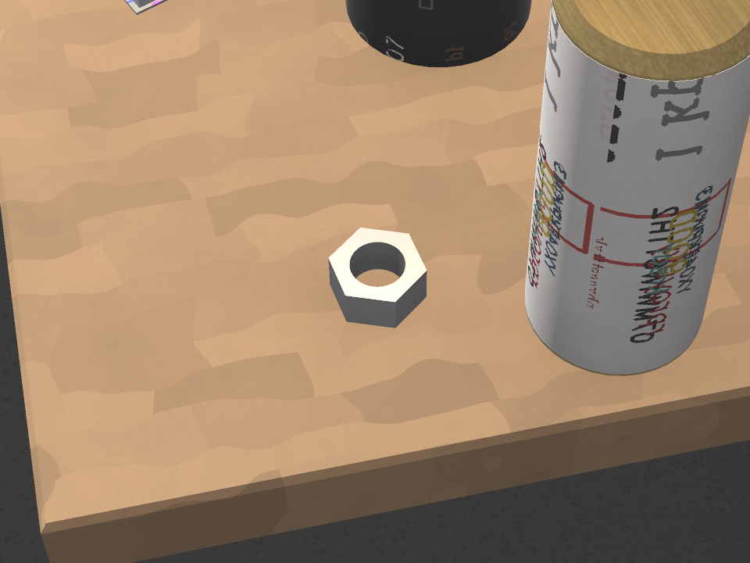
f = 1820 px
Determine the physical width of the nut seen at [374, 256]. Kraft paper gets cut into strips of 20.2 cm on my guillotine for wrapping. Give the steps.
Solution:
Distance from the camera ≈ 53.9 cm
Edges: (329, 271), (426, 283)
Apparent span = √((426 − 329)² + (283 − 271)²) = 98 px
Physical span = distance from the camera × apparent span / focal length = 53.9 × 98 / 1820 = 2.9 cm
